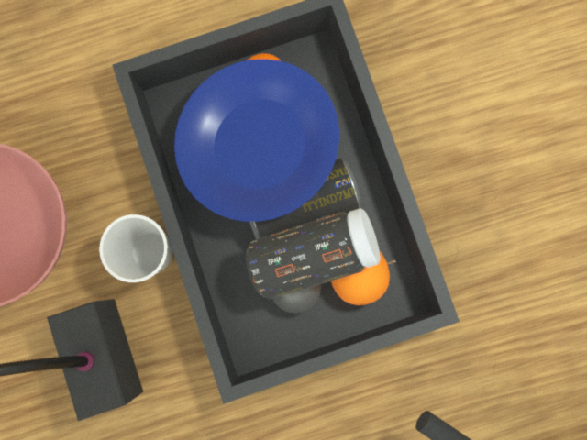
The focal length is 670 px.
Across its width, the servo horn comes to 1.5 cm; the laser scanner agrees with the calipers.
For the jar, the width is 6 cm.
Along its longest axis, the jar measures 13 cm.
